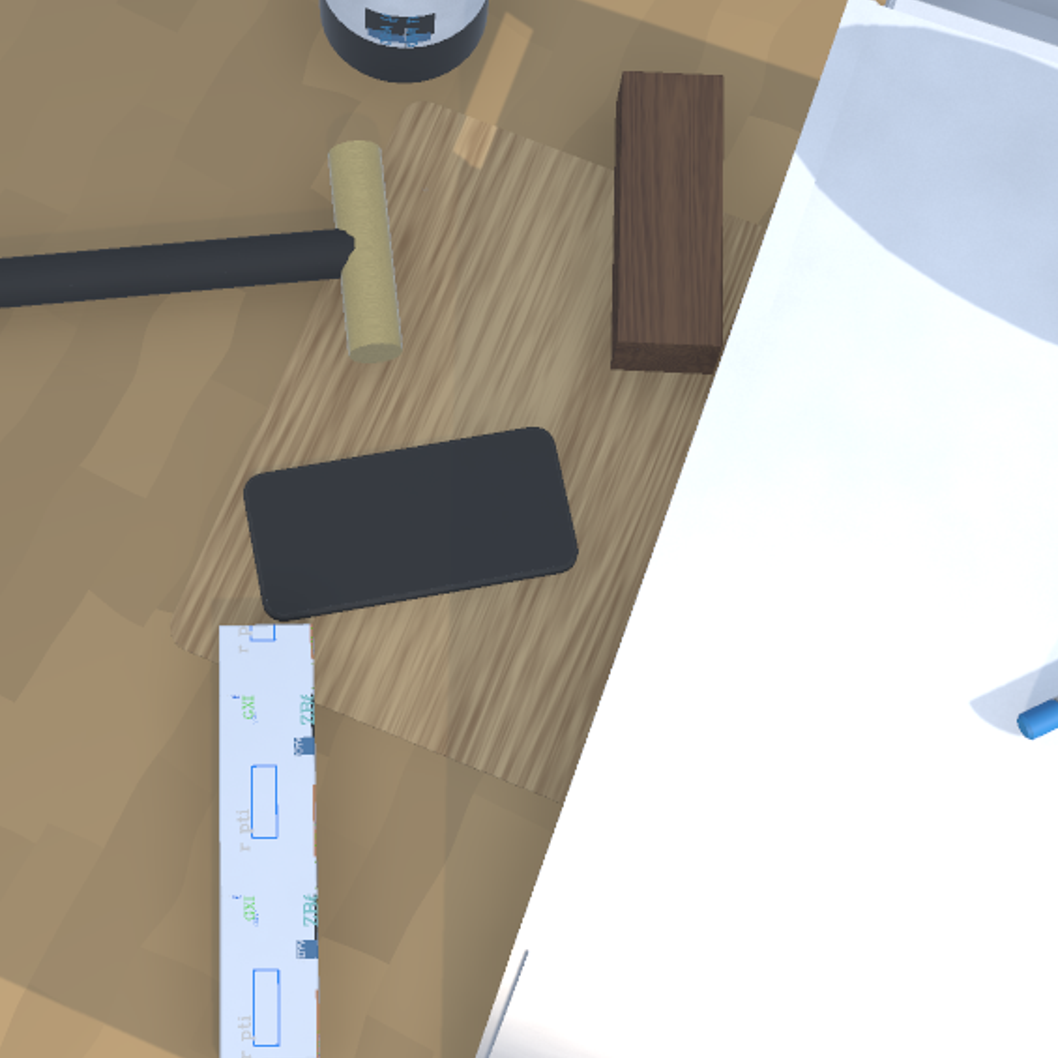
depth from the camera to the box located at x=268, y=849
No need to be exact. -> About 1.3 m.
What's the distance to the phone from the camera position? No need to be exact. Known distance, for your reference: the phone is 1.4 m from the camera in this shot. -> 1.4 m.
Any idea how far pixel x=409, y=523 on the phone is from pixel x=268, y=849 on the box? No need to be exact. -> About 0.2 m.
